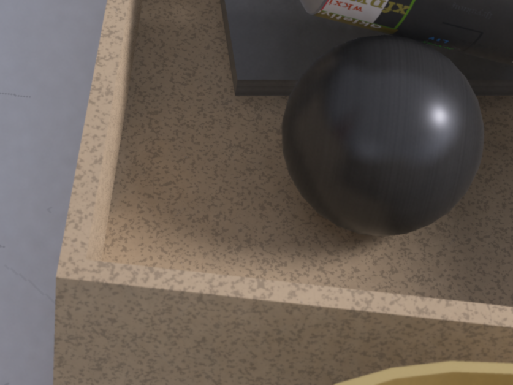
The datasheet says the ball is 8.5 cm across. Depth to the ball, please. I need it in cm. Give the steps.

Real size ~ 8.5 cm (as stated)
Edges: (282, 148), (482, 123)
Size in the image = sqrt((482 - 282)**2 + (148 - 123)**2) = 202 px
Focal length ~ 1400 px
Distance = focal length * real size / size in the image = 1400 * 8.5 / 202 = 58.9 cm
